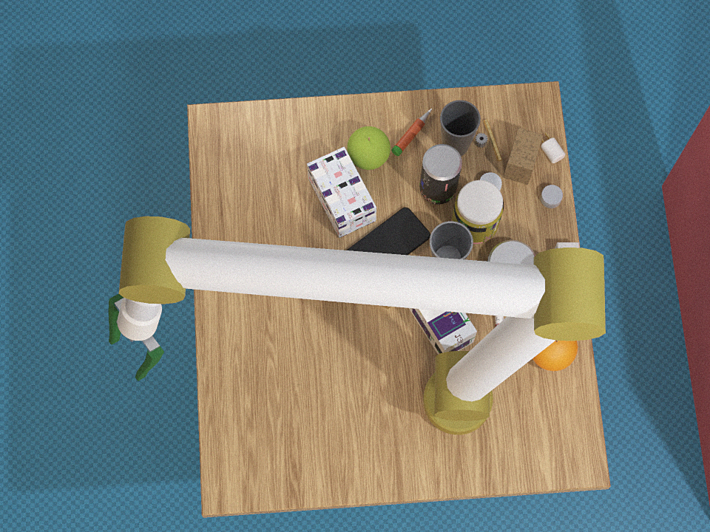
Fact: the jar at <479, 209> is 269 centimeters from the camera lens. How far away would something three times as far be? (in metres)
8.07 meters.
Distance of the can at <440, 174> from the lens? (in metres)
2.7 meters.
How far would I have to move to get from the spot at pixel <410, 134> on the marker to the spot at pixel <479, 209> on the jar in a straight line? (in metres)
0.27 meters.
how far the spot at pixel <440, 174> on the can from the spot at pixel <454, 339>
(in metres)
0.33 meters.
